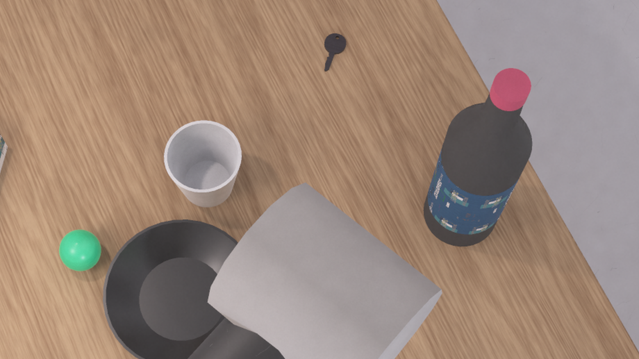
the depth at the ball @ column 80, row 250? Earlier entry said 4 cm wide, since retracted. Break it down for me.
Physical size ≈ 4.2 cm
Edge pixels: (65, 264), (95, 235)
Apparent size = √((95 - 65)² + (264 - 235)²) = 42 px
Focal length ≈ 1190 px
Distance from the camera = focal length × physical size / apparent size = 1190 × 4.2 / 42 = 119.0 cm
